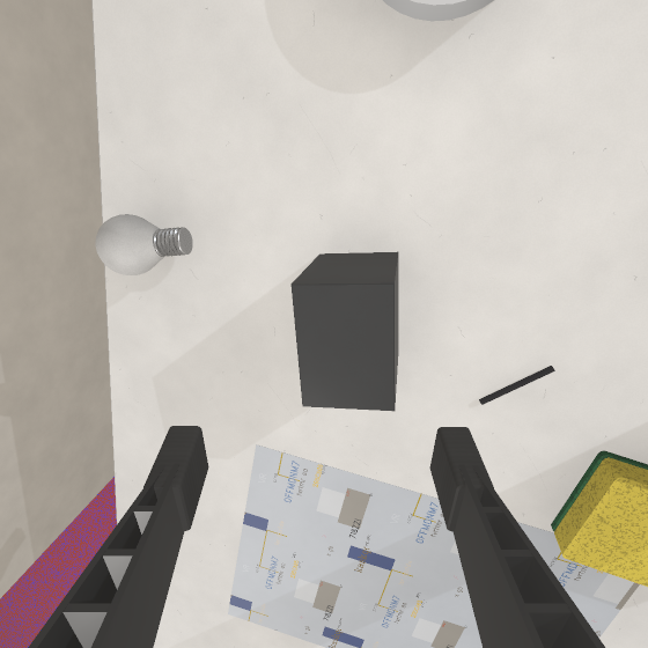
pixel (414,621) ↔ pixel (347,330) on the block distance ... 309 millimetres
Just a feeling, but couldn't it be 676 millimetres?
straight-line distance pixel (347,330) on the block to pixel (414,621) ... 309 millimetres
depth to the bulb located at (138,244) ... 247 millimetres
